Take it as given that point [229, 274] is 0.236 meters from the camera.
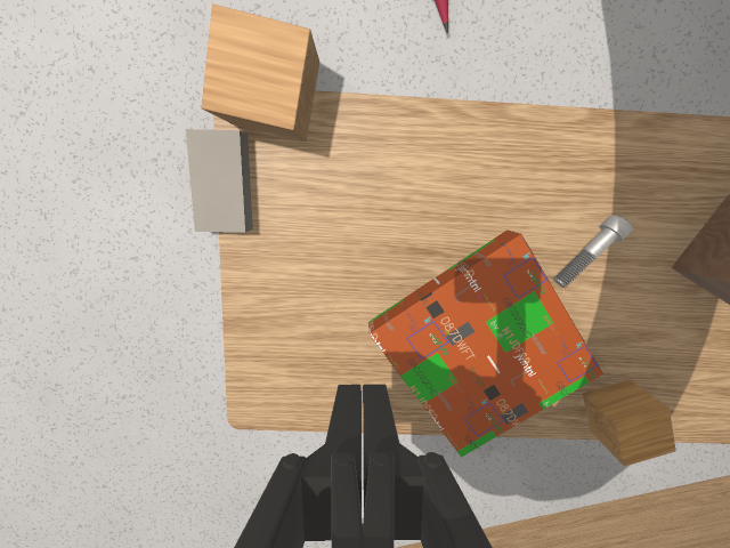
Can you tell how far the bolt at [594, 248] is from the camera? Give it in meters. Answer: 0.225 meters
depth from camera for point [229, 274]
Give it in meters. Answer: 0.236 meters
